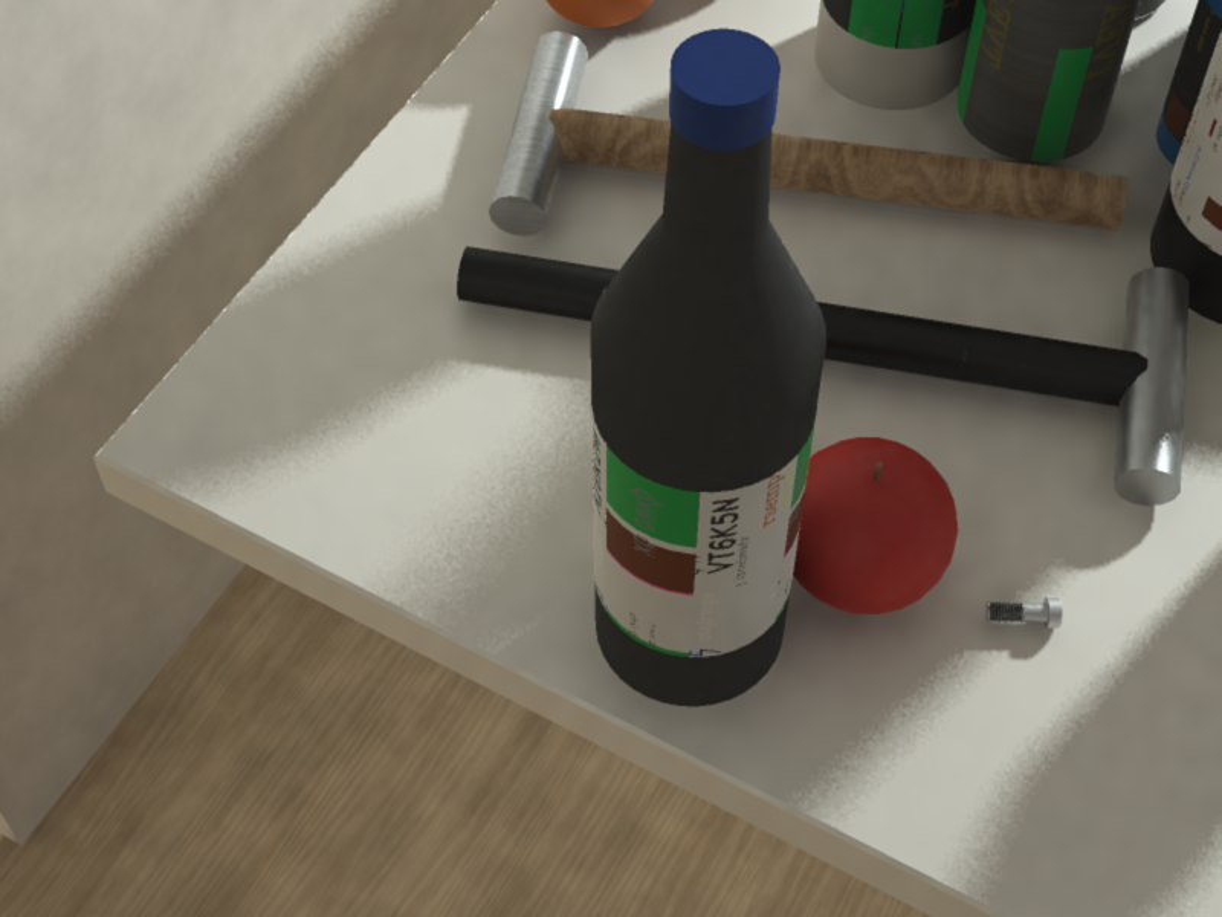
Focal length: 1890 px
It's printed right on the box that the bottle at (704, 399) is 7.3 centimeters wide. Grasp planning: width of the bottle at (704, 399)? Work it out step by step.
Physical span ≈ 7.3 cm (your figure)
Answer: 7.3 cm
